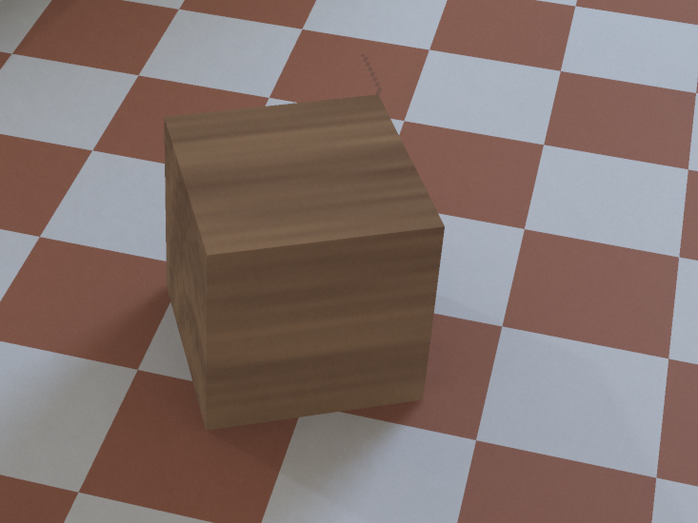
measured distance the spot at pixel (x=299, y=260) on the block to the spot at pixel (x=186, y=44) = 103 mm.
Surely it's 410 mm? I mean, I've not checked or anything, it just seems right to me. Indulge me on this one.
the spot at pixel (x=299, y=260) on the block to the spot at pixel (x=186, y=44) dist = 103 mm.
